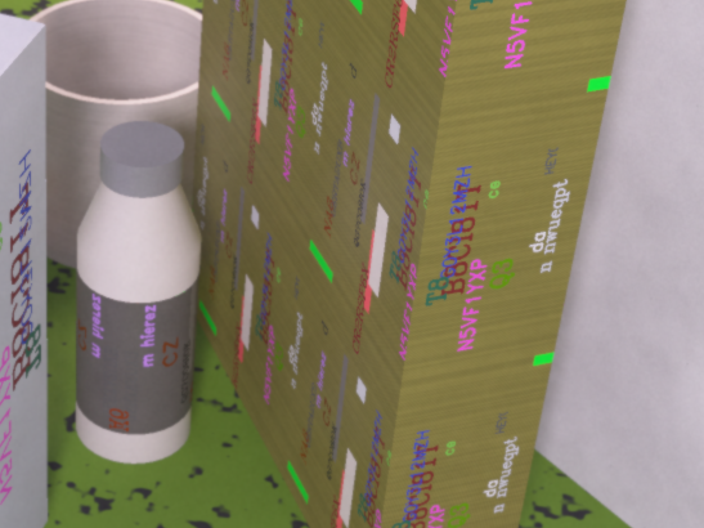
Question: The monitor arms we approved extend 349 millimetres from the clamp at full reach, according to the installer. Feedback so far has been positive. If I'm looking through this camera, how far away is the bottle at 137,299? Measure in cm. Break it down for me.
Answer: Real size ≈ 4.5 cm
Edges: (76, 290), (197, 293)
Size in the image = √((197 - 76)² + (293 - 290)²) = 121 px
Focal length ≈ 2030 px
Depth = focal length · real size / size in the image = 2030 · 4.5 / 121 = 75.5 cm
